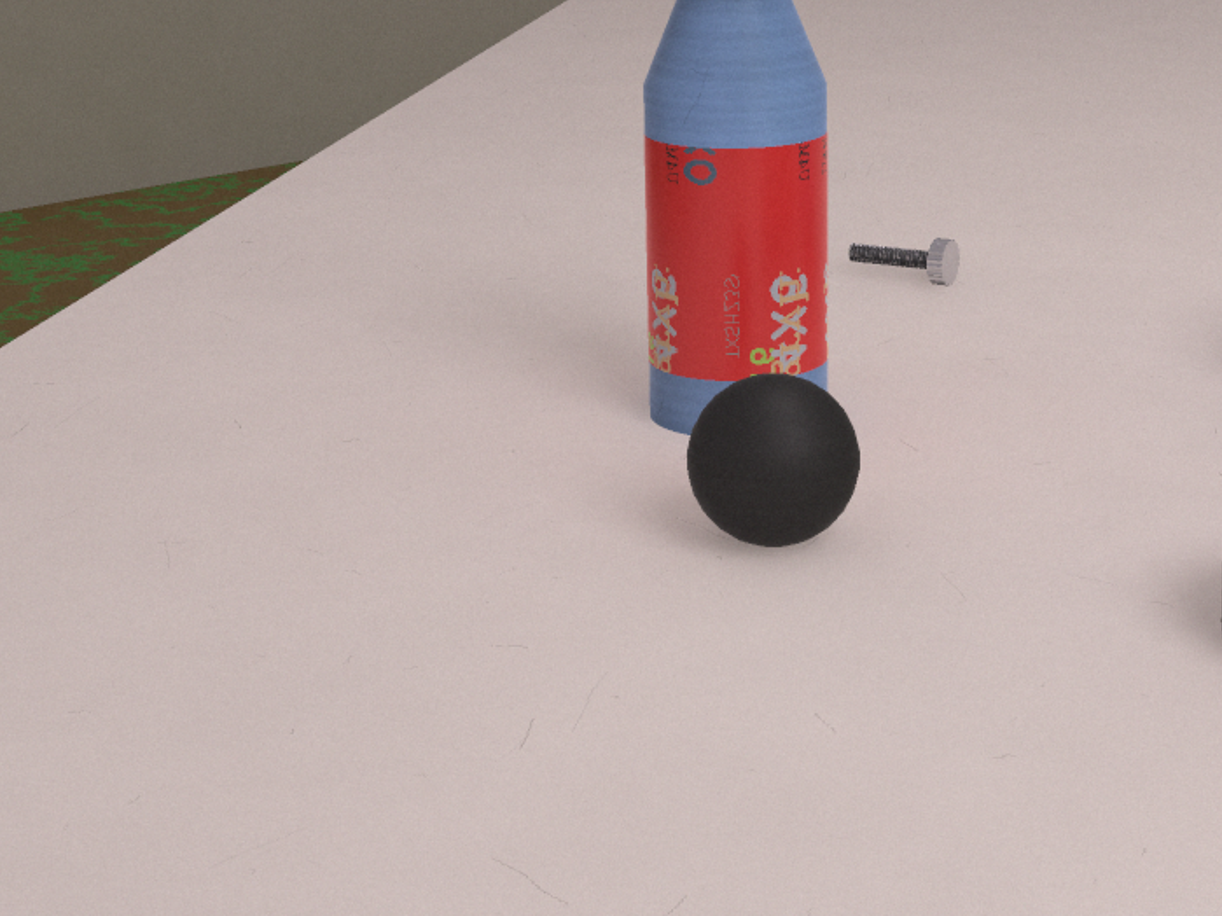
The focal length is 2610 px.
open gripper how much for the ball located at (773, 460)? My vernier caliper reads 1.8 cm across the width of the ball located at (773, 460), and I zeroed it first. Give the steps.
Real span = 1.8 cm (from the question)
No estimate is needed, so the answer is 1.8 cm.
